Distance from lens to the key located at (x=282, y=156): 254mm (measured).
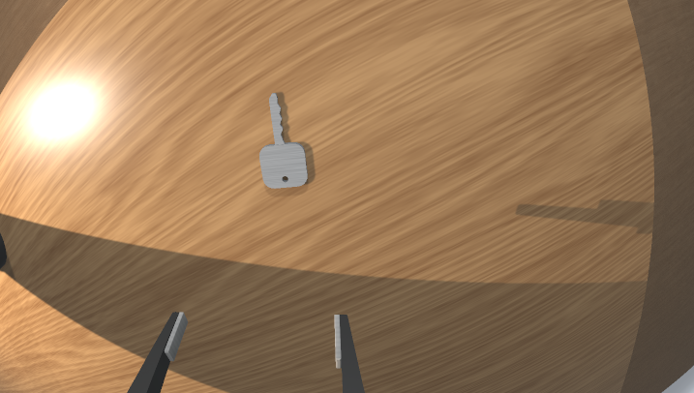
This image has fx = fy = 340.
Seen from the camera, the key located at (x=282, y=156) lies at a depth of 254mm.
